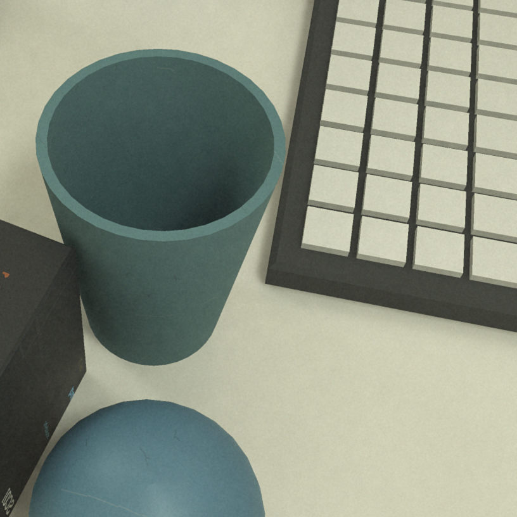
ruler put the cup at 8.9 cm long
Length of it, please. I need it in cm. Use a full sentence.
Along its longest axis, the cup measures 8.9 cm.

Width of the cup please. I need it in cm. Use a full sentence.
The cup has a width of 6.2 cm.

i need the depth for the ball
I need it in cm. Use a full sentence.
Measured from the camera, the ball is 20.9 cm away.

